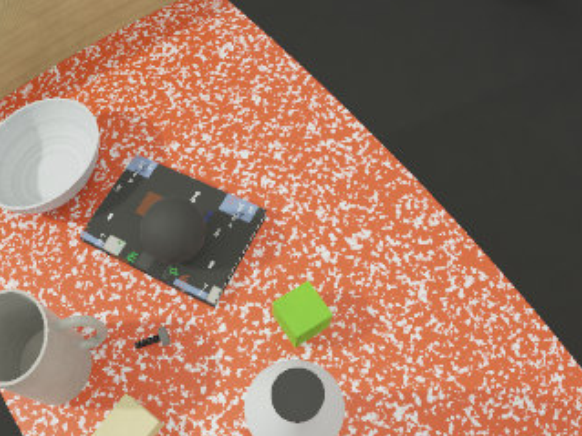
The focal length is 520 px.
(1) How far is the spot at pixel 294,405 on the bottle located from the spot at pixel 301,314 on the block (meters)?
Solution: 0.208 m.
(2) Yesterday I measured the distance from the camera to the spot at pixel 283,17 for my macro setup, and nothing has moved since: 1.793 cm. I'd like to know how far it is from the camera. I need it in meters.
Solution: Roughly 1.793 m. The 1.793 cm figure must have the wrong number or unit.
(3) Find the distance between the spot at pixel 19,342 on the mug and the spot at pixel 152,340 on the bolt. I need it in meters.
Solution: 0.146 m.
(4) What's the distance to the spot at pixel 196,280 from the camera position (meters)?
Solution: 0.521 m.
